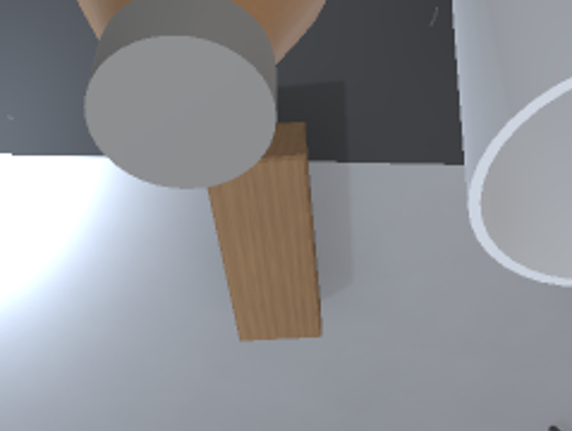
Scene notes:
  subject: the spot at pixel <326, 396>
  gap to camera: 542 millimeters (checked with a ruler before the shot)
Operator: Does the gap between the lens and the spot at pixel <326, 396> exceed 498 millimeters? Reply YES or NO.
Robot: YES
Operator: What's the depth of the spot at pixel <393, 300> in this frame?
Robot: approximately 471 millimeters
